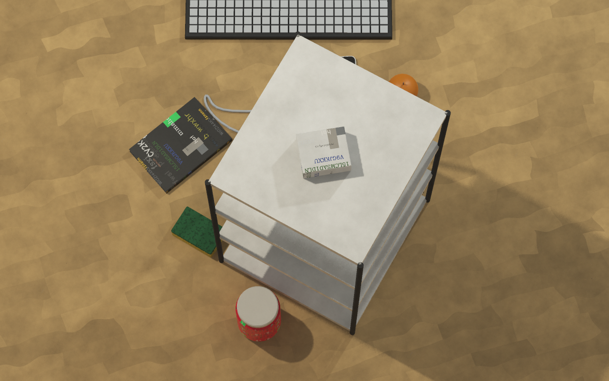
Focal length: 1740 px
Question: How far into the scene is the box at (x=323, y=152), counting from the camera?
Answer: The camera sees the box at (x=323, y=152) at a depth of 2.99 m.

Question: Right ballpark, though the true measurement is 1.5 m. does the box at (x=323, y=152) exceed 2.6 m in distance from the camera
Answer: No

